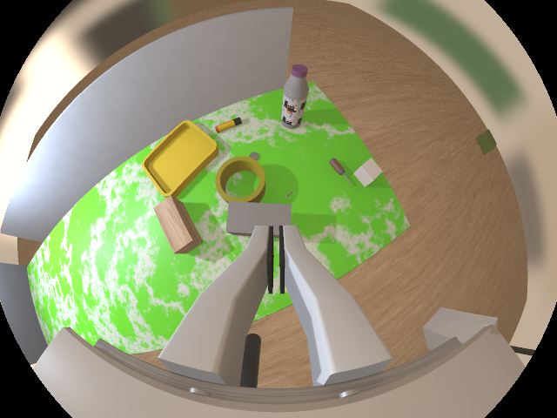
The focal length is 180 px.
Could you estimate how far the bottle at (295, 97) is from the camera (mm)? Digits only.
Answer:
312
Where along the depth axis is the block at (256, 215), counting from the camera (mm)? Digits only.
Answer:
299
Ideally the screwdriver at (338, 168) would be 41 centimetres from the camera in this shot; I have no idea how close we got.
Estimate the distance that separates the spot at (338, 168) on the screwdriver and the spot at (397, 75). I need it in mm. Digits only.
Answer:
2276
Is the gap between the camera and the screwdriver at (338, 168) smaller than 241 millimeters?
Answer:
no
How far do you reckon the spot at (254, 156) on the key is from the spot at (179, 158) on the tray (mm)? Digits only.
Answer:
184
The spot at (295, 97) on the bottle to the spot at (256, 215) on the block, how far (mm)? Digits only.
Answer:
242
